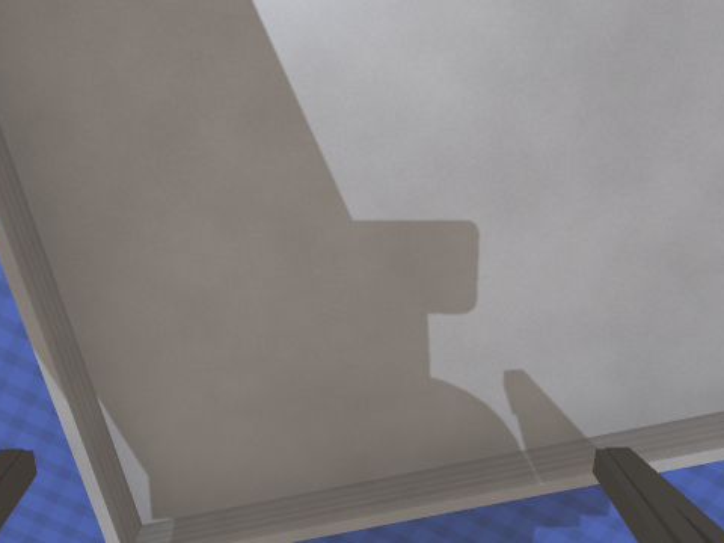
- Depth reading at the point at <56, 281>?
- 183 mm
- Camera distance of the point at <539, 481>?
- 190 mm
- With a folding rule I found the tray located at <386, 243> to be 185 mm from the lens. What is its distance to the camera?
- 185 mm
